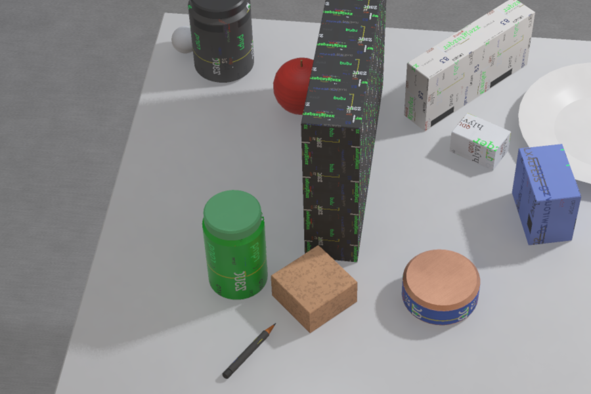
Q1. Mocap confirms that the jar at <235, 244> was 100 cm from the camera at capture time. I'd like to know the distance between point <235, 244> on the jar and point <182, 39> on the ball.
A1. 30 cm

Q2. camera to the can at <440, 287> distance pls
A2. 103 cm

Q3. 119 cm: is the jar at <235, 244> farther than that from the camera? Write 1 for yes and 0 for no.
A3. 0

